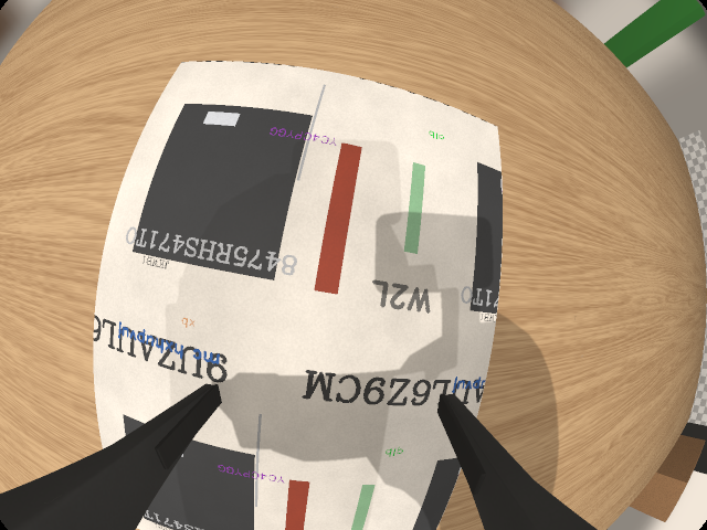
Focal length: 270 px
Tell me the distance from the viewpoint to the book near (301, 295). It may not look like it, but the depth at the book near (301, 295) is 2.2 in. That's given as 2.2 in.
